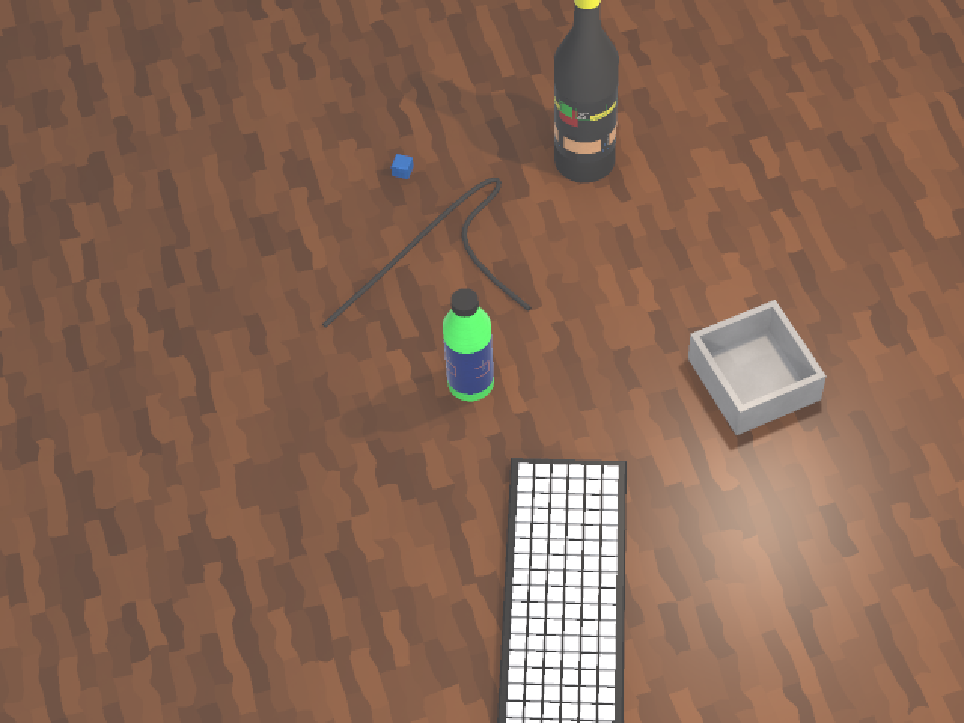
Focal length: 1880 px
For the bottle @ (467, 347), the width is 0.05 meters.
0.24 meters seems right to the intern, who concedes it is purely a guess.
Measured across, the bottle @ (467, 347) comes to 0.05 meters.
